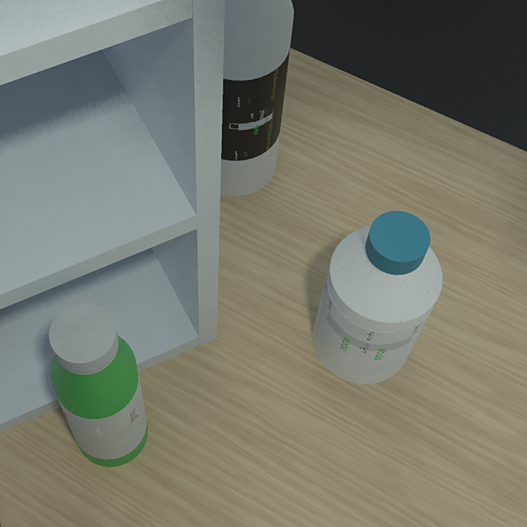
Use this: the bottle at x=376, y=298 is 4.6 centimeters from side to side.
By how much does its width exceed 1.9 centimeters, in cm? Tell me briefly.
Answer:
Going by the figure you gave, it's 2.7 centimeters.
